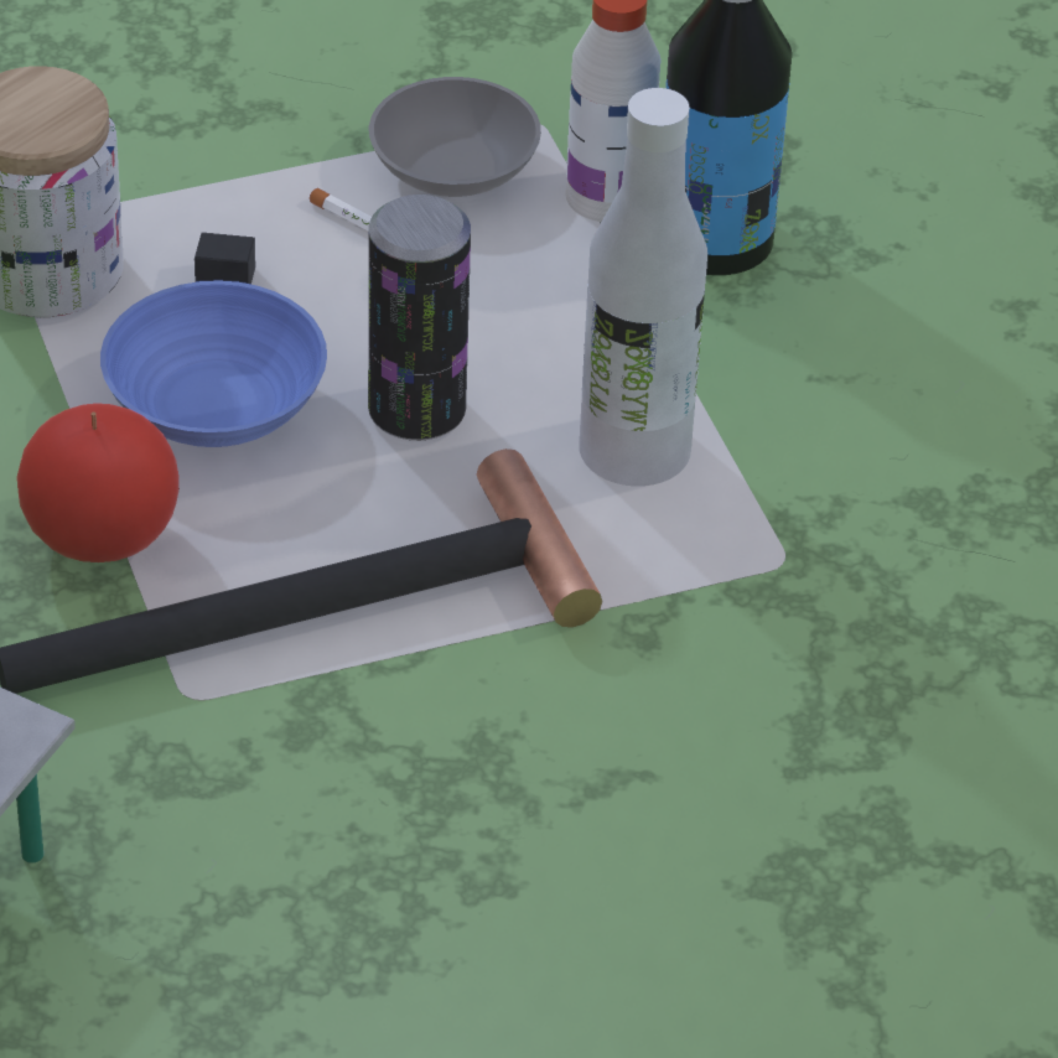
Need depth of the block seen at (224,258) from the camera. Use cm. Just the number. 213
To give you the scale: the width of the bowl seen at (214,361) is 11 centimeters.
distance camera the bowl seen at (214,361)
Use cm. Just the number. 191
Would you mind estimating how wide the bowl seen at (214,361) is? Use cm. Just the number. 11
